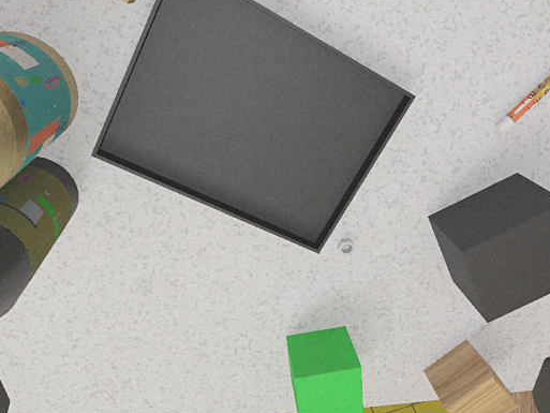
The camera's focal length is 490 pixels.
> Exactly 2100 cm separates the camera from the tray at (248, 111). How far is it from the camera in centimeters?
It looks closer to 26.9 cm, so I'd double-check that 2100 cm.
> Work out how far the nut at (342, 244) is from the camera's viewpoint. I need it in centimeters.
30.6 cm
